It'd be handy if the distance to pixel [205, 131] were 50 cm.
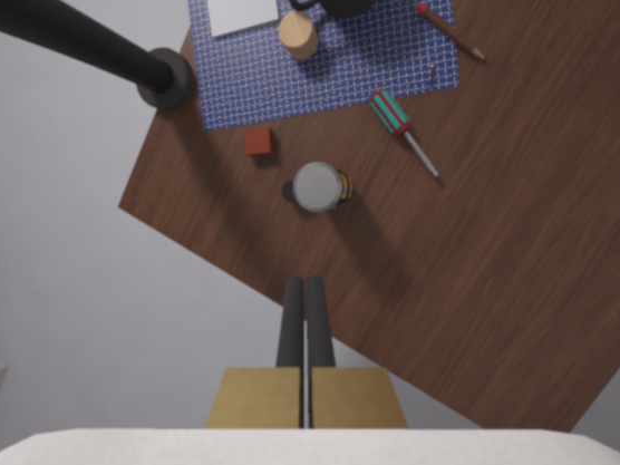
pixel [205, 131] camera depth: 52.1 cm.
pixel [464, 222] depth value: 46.4 cm.
